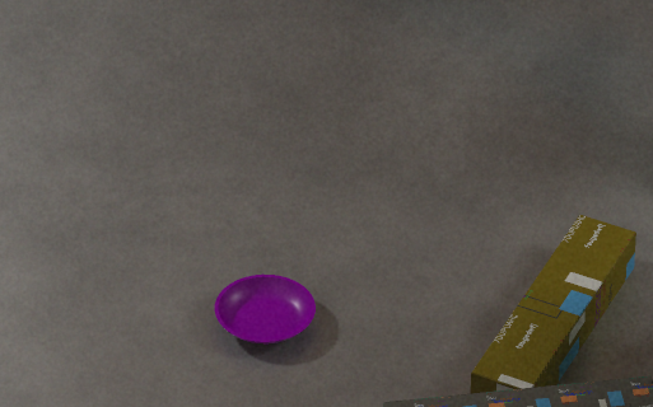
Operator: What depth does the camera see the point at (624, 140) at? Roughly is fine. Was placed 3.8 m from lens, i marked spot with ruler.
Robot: 3.8 m
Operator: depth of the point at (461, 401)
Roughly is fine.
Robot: About 3.5 m
